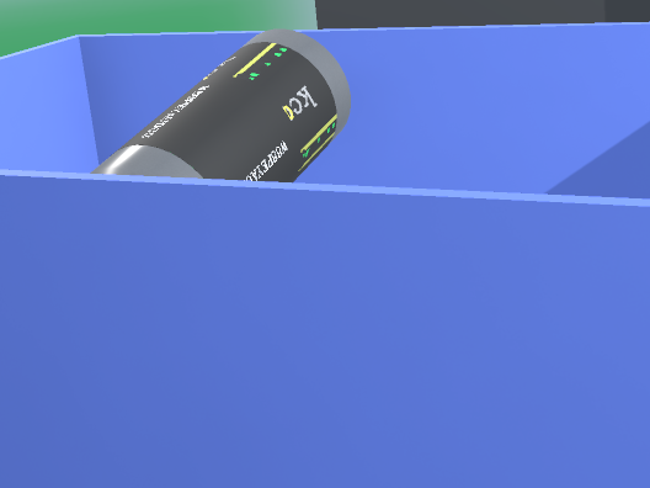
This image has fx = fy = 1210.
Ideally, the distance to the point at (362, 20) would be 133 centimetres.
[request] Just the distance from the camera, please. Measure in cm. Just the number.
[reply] 81.1
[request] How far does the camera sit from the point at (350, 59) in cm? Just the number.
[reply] 59.3
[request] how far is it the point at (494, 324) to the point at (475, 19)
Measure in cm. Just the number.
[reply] 48.1
